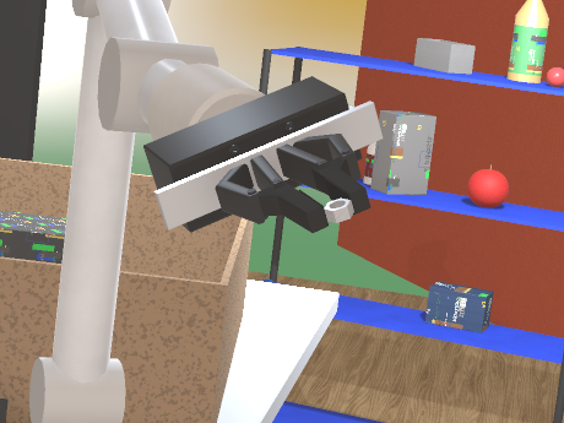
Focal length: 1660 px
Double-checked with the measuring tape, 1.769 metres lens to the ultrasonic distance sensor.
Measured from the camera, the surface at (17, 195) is 2.155 metres away.
